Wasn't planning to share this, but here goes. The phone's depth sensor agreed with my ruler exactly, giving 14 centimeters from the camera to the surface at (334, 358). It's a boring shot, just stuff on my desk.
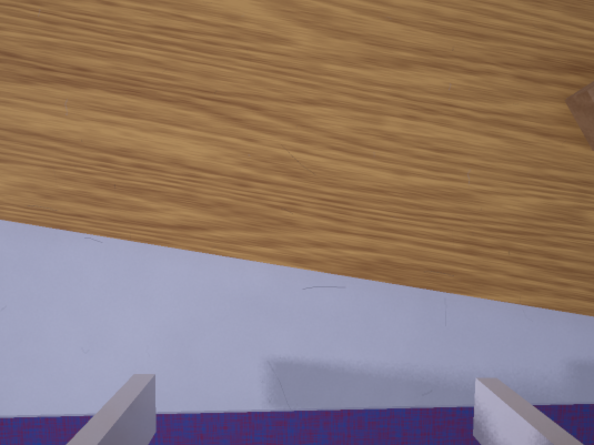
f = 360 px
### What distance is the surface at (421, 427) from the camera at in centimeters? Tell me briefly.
89.6 centimeters from the camera.

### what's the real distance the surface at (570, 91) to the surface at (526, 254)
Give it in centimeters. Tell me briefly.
Straight line: 6.2 centimeters.

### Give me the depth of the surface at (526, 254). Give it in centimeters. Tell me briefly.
The depth is 14 centimeters.

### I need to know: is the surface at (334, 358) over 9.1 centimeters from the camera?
yes

